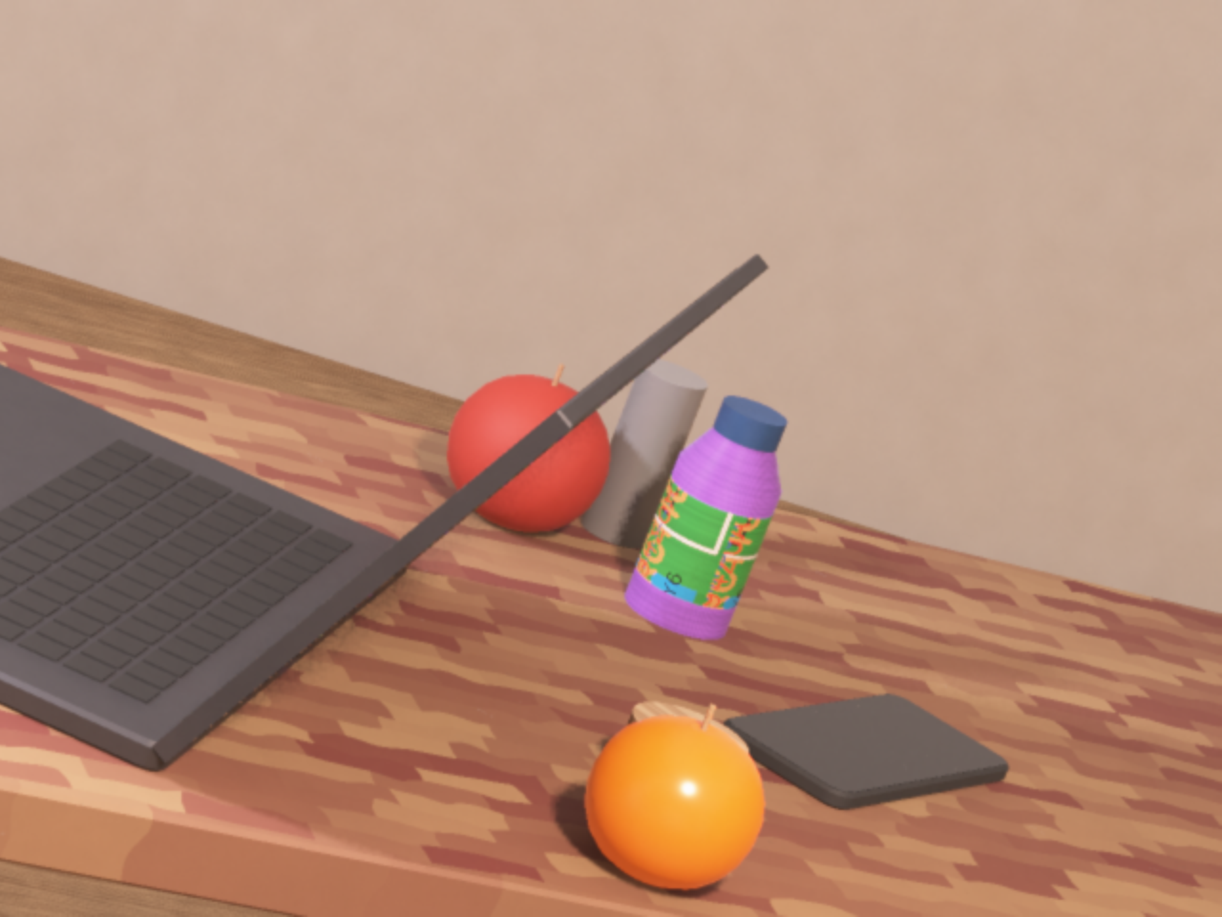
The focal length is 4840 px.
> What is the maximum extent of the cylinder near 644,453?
approximately 0.3 feet
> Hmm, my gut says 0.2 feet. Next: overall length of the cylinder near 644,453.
approximately 0.3 feet
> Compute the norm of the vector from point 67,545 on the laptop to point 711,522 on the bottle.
approximately 1.1 feet
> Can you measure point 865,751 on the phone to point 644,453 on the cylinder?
approximately 0.7 feet
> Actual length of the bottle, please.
approximately 0.3 feet
